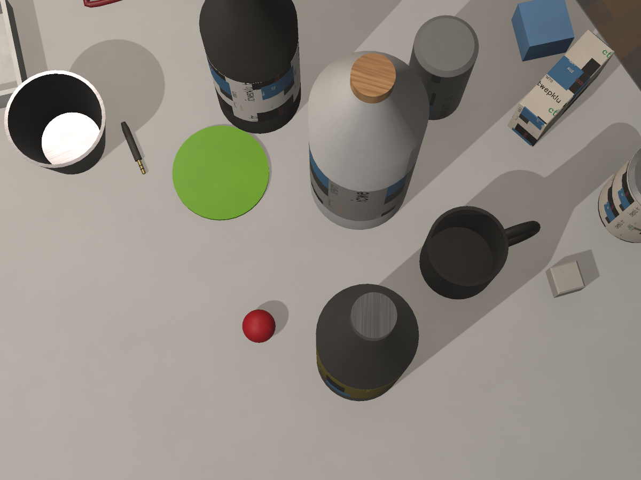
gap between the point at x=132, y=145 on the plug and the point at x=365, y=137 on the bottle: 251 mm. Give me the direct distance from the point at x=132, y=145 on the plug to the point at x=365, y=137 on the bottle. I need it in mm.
The straight-line distance between the point at x=132, y=145 on the plug and the point at x=365, y=137 on the bottle is 251 mm.
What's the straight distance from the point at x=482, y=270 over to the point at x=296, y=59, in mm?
The 3D distance between the point at x=482, y=270 and the point at x=296, y=59 comes to 196 mm.
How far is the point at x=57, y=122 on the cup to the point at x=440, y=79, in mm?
The distance from the point at x=57, y=122 on the cup to the point at x=440, y=79 is 273 mm.
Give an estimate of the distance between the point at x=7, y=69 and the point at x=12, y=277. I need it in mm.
The vector from the point at x=7, y=69 to the point at x=12, y=277 has a length of 147 mm.
